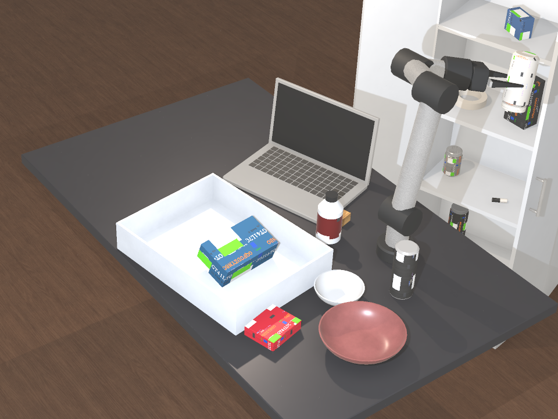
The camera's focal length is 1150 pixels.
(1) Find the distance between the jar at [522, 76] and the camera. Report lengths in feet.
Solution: The jar at [522, 76] sits about 8.9 feet away.
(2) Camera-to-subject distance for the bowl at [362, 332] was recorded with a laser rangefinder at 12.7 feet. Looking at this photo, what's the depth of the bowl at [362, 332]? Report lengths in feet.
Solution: That's given as 12.7 feet.
